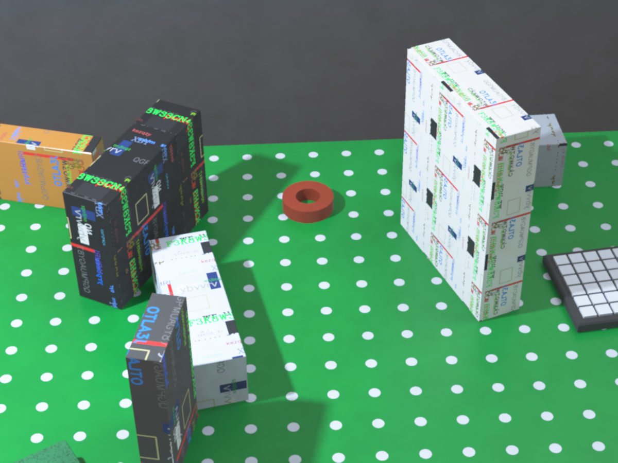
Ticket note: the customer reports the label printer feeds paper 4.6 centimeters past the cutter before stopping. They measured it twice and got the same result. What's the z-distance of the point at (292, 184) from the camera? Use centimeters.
169 centimeters
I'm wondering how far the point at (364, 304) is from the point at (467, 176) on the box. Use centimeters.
21 centimeters
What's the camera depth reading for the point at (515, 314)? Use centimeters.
151 centimeters
